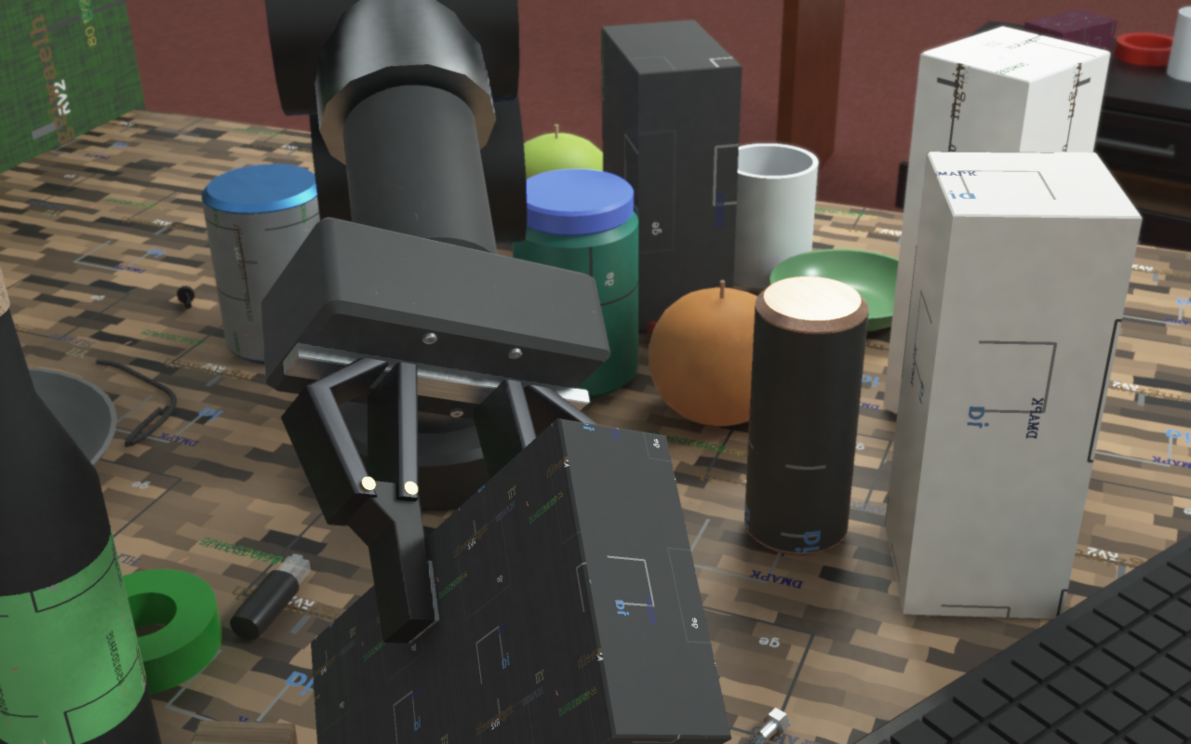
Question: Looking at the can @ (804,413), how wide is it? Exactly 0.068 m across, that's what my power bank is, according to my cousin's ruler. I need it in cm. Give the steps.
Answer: Depth ≈ 65.4 cm
Endpoints: (750, 412), (858, 419)
Size in the image = √((858 − 750)² + (419 − 412)²) = 108 px
Focal length ≈ 1360 px
True size = depth × size in the image / focal length = 65.4 × 108 / 1360 = 5.2 cm
